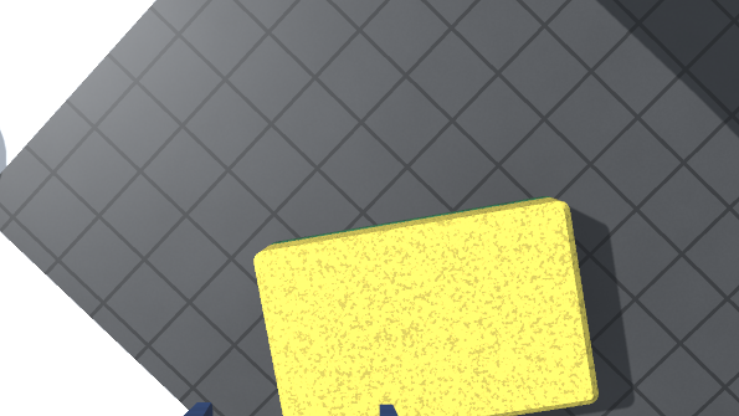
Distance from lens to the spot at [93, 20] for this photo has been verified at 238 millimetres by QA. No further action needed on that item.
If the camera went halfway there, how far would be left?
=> 119 millimetres.
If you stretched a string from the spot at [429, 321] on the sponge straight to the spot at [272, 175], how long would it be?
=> Roughly 69 millimetres.
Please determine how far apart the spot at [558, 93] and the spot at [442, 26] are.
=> Roughly 41 millimetres.
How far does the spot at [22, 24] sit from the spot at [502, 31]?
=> Roughly 152 millimetres.
